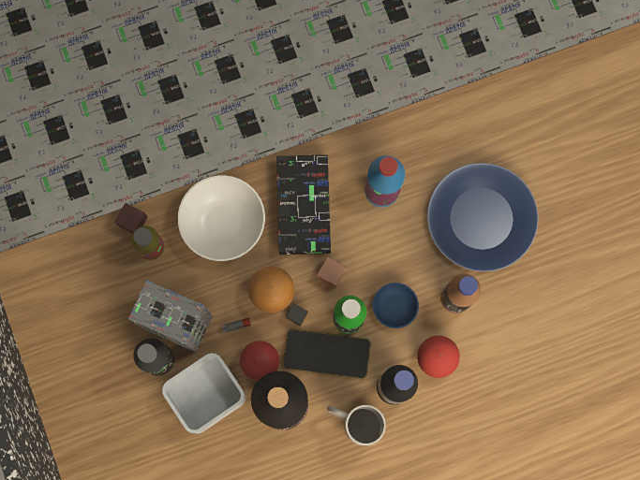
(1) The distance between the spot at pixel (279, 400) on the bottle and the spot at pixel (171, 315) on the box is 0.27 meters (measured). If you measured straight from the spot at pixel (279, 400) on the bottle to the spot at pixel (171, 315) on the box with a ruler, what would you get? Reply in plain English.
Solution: As the crow flies, the spot at pixel (279, 400) on the bottle to the spot at pixel (171, 315) on the box is 0.27 meters.
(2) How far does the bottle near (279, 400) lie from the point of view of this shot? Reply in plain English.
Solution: Relative to the camera, the bottle near (279, 400) sits at a depth of 1.7 meters.
